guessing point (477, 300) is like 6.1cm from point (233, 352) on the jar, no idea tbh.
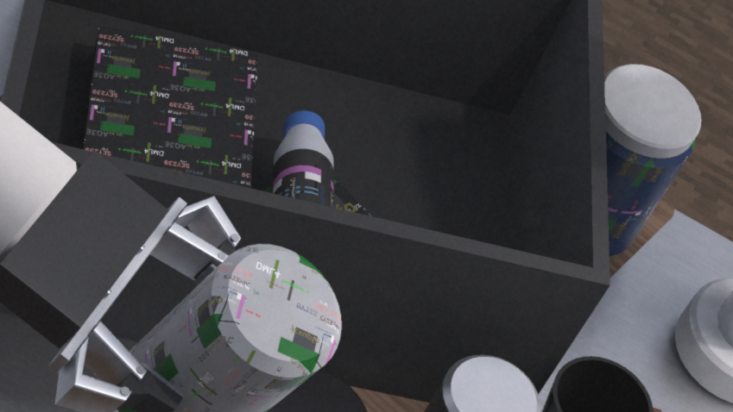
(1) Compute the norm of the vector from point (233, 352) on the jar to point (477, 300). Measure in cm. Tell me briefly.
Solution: My estimate is 36.8cm.
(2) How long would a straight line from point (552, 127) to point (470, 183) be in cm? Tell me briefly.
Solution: I get 9.9cm.
